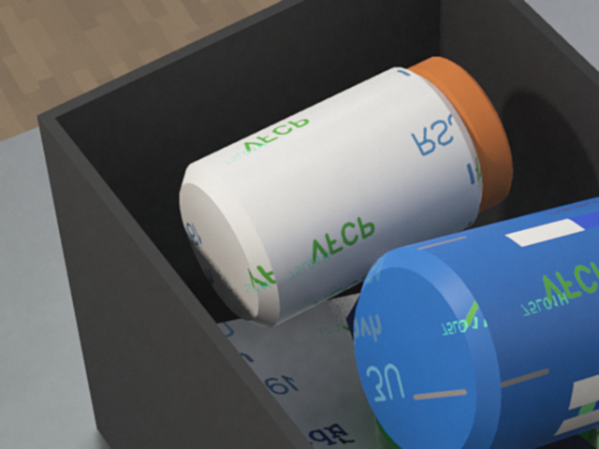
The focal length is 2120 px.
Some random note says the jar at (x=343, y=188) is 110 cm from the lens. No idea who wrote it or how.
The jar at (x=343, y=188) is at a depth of 82 cm.
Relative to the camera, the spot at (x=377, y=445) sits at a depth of 88 cm.
